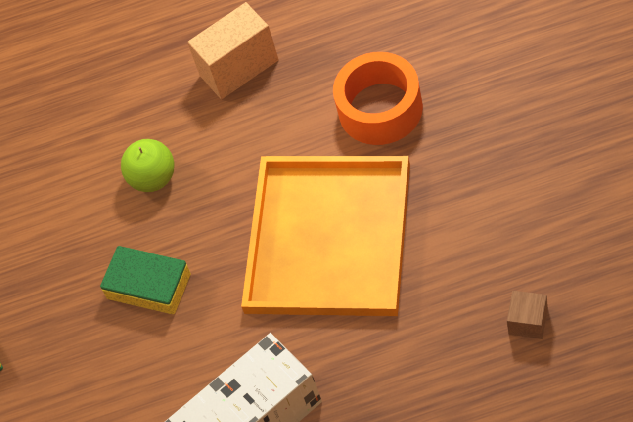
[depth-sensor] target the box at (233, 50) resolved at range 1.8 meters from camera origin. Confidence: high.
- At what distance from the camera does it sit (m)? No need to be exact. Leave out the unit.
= 1.8
